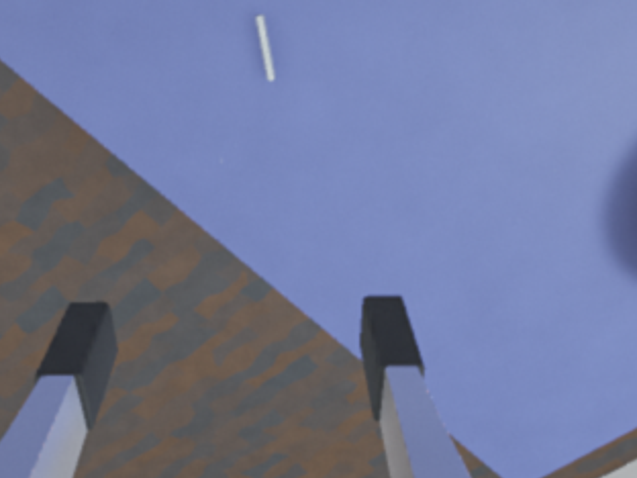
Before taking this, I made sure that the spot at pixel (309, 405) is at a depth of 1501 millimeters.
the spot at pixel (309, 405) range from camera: 1501 millimeters
